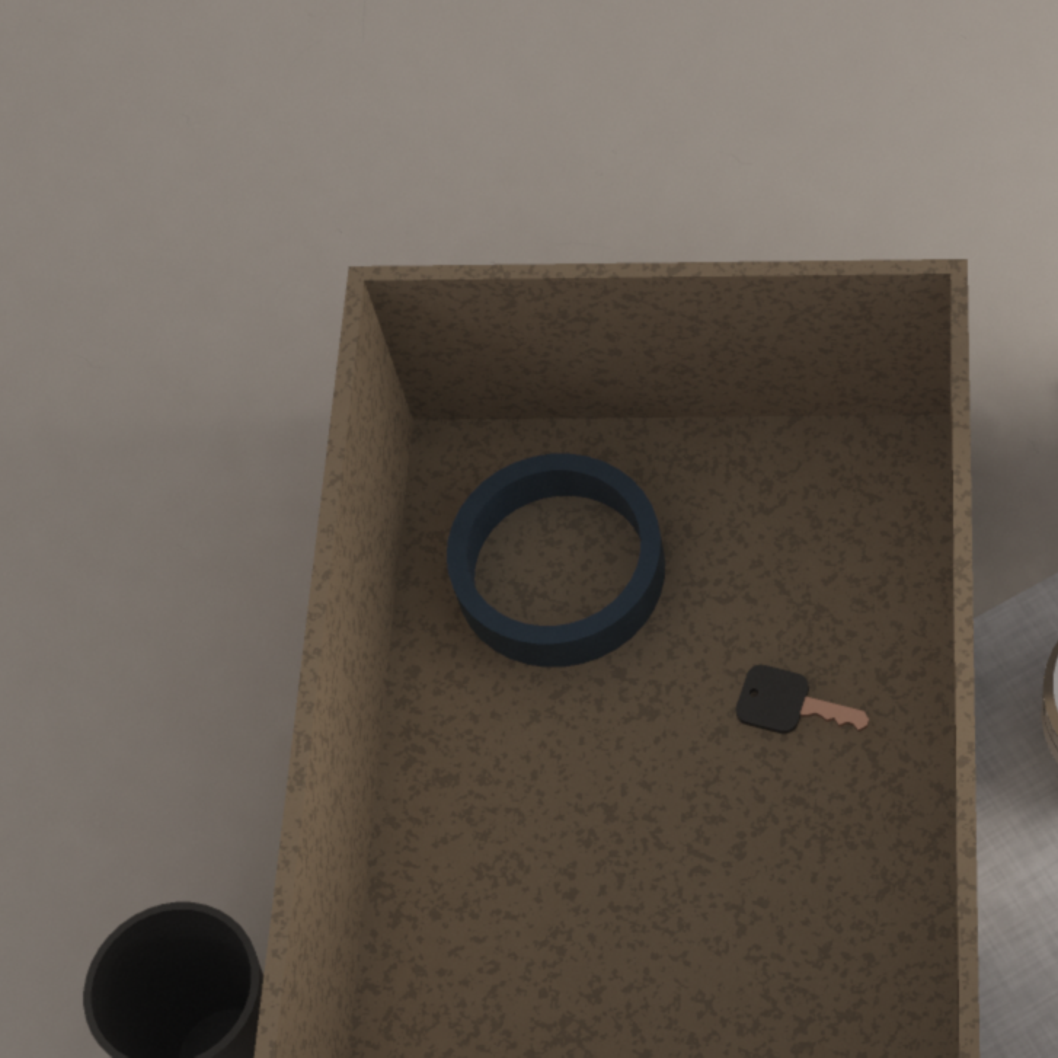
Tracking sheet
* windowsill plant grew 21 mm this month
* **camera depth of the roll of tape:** 1205 mm.
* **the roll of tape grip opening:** 91 mm.
